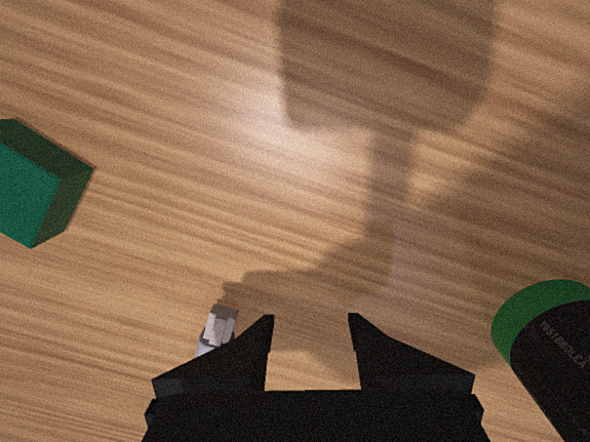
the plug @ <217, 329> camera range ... 13 cm
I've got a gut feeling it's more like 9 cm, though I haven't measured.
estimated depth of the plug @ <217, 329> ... 13 cm
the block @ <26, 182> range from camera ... 11 cm
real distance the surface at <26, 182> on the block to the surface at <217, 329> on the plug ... 9 cm
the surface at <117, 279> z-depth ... 14 cm
